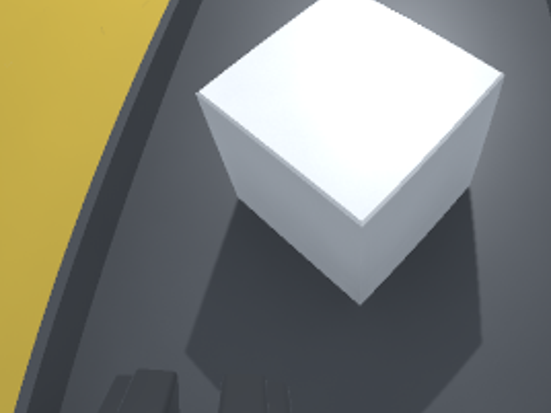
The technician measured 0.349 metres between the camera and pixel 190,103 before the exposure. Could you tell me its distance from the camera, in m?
0.349 metres
